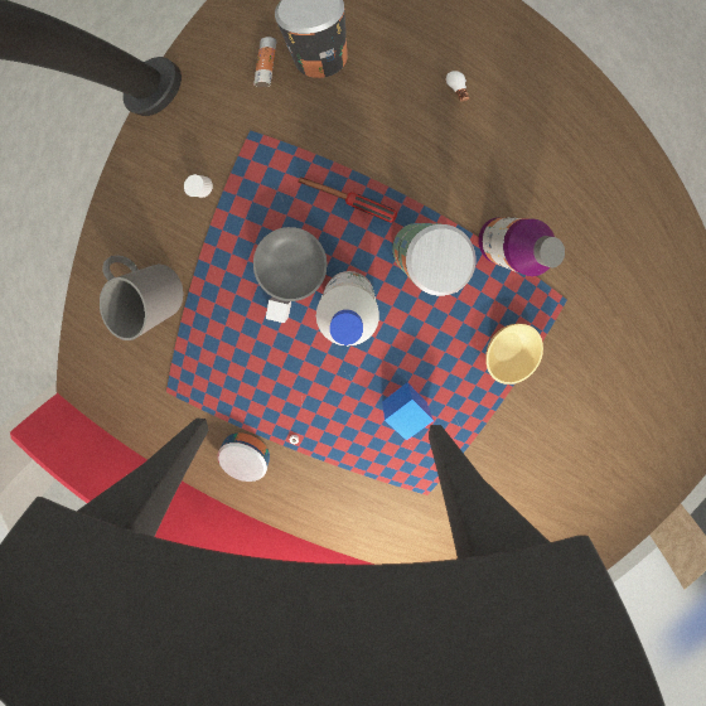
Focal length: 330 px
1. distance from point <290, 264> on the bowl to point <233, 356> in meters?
0.158
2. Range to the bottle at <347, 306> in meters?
0.3
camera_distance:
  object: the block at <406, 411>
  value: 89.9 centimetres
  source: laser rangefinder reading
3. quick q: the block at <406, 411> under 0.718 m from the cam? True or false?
false
